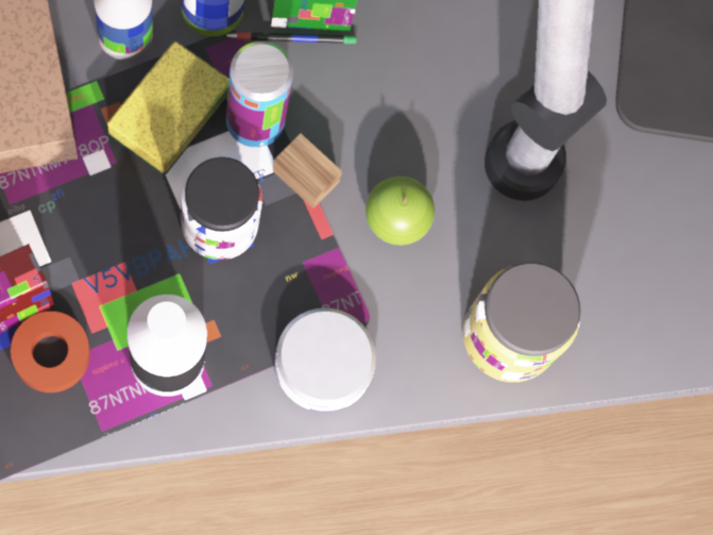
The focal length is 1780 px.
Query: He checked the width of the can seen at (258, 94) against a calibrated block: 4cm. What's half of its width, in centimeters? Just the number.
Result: 2
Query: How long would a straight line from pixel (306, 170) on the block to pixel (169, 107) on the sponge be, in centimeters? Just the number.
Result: 11
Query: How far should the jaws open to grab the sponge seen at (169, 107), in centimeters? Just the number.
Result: 5
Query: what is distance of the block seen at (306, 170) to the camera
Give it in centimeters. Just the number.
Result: 123
